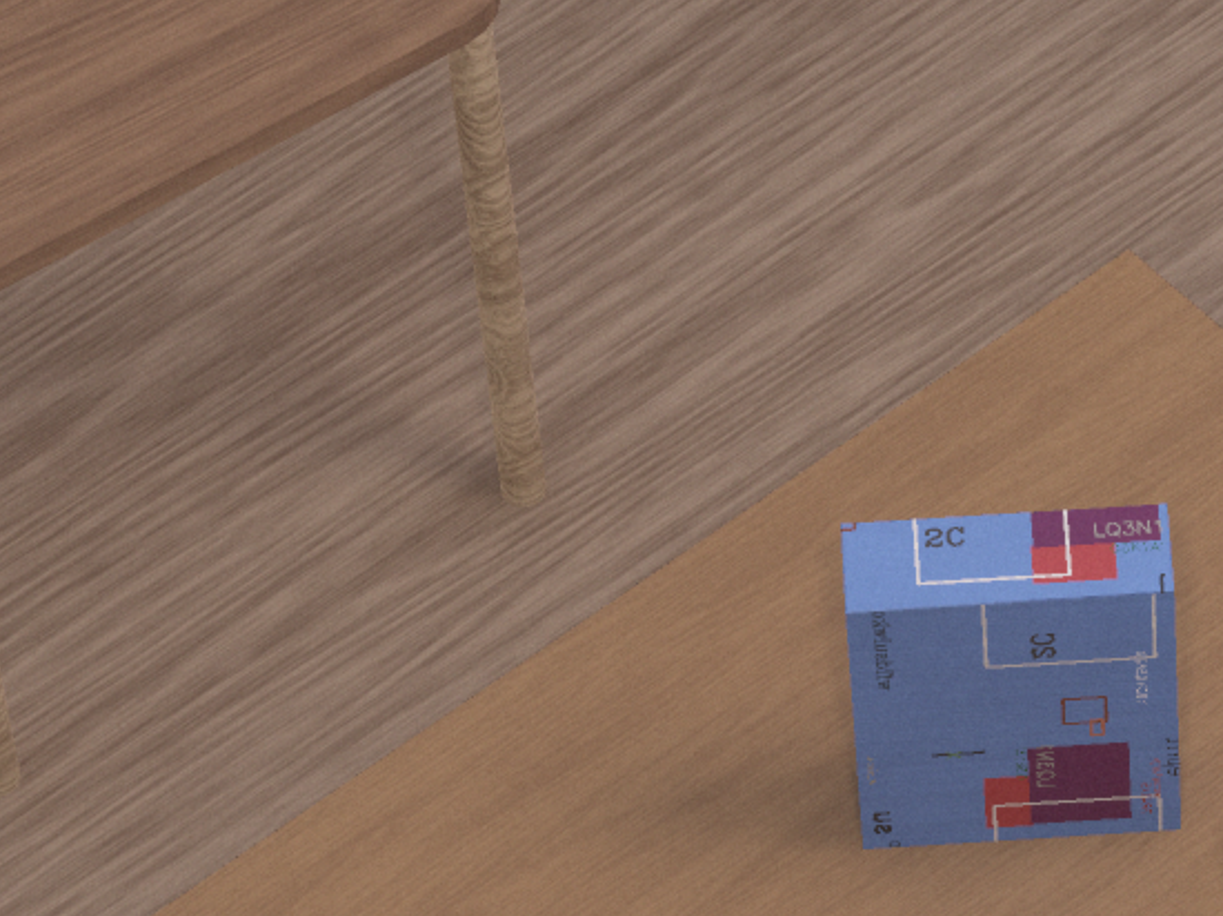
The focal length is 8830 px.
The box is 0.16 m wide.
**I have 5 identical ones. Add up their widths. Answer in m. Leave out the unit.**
0.8

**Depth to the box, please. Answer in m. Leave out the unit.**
4.38

